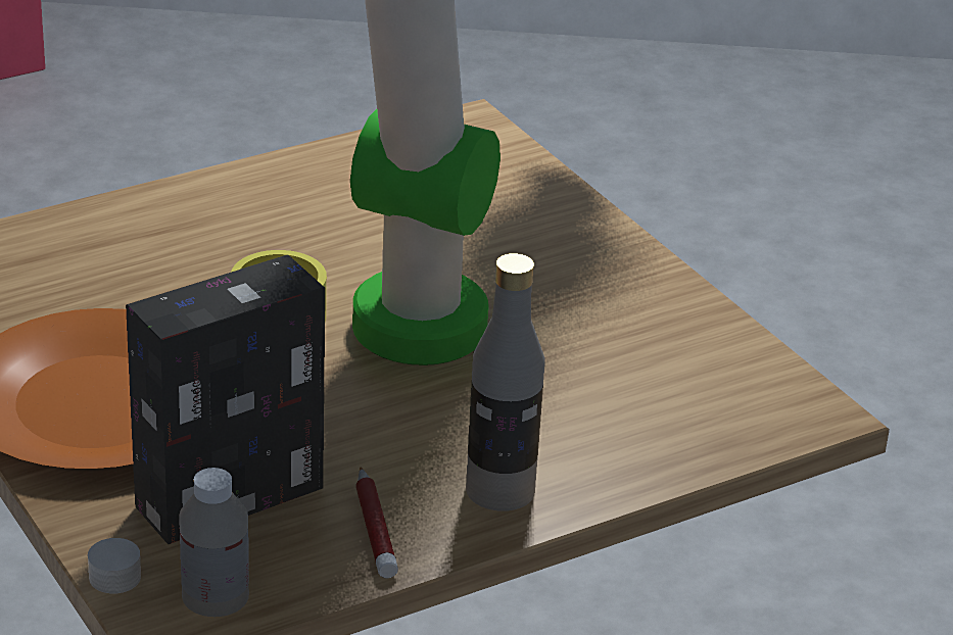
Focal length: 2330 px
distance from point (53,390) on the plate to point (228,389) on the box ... 0.29 m
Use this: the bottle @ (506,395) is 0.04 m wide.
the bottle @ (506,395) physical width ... 0.04 m
